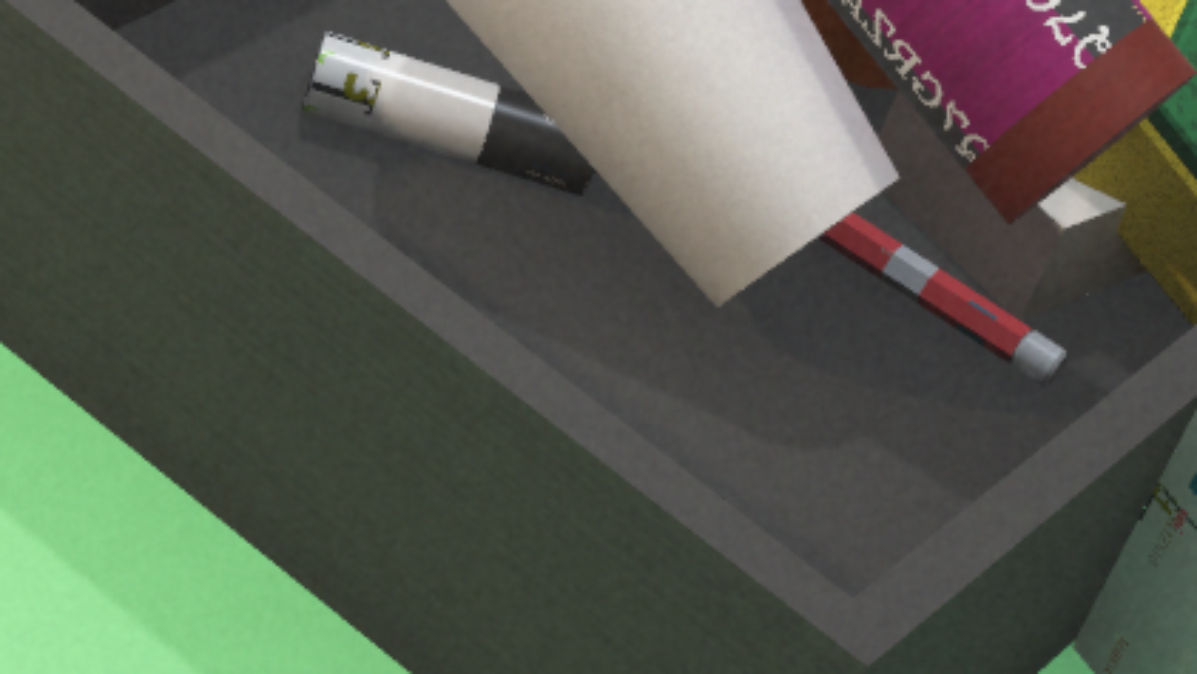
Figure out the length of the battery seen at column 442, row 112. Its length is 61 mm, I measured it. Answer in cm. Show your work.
Actual size: about 6.1 cm (as stated)
So the length is 6.1 cm.
